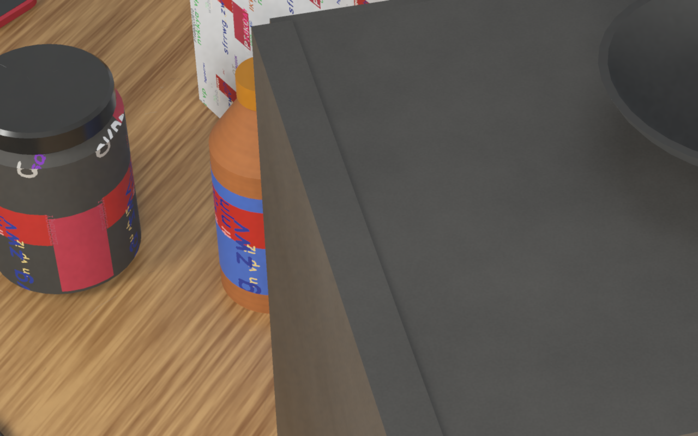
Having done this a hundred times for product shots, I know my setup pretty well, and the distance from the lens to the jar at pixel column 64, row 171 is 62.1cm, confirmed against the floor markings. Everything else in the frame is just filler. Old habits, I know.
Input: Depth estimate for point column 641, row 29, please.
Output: 39cm.
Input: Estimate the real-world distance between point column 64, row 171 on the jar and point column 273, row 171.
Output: 22.5cm.
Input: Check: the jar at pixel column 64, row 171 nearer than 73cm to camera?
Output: Yes.
